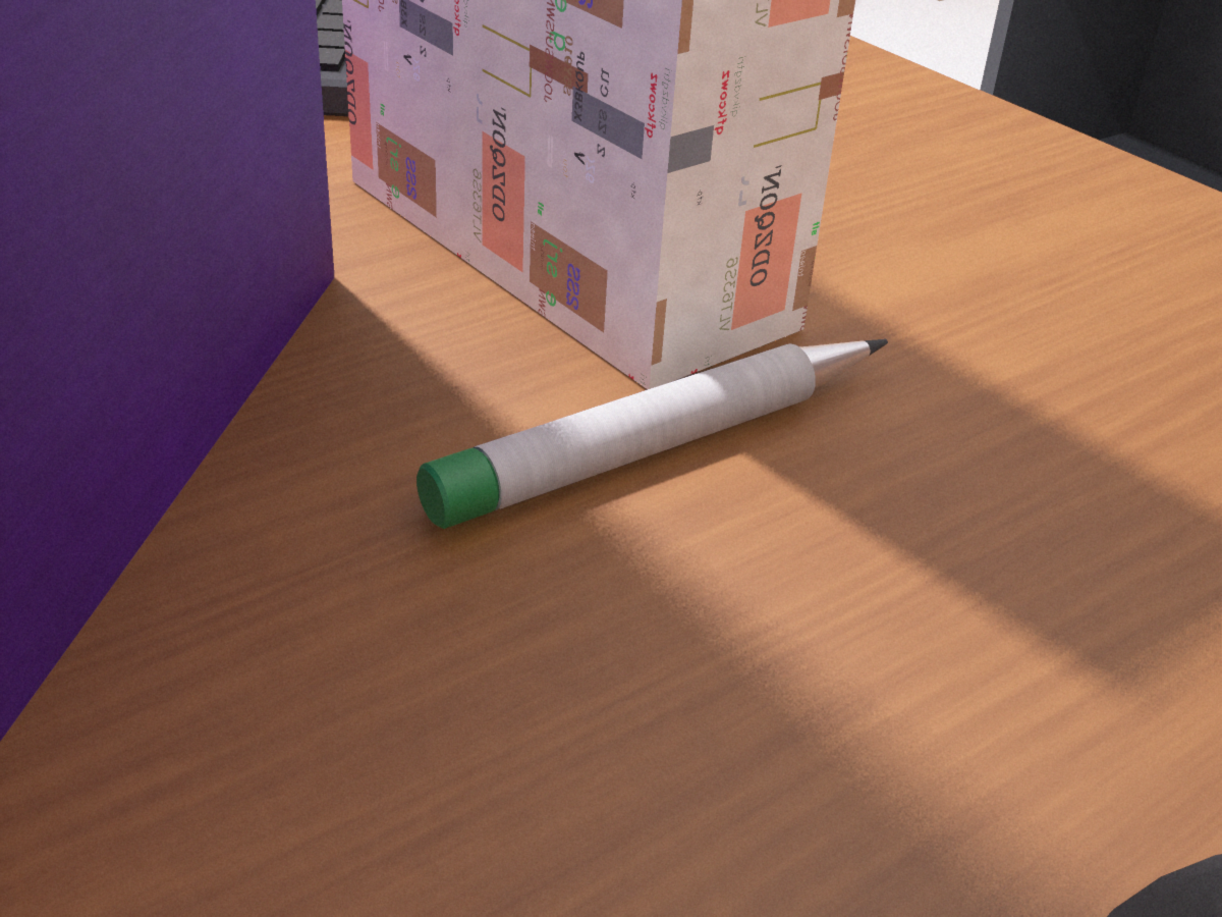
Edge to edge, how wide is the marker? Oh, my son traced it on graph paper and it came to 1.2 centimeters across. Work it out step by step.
True size ≈ 1.2 cm (given)
So the width is 1.2 cm.
